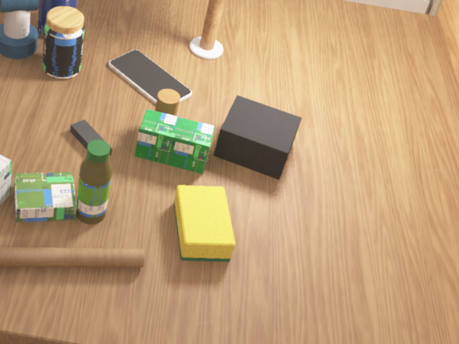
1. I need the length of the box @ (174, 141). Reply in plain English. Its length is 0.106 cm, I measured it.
0.106 cm can't be right. It looks like about 0.106 m.
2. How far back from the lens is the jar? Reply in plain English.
The camera is 1.283 m from the jar.
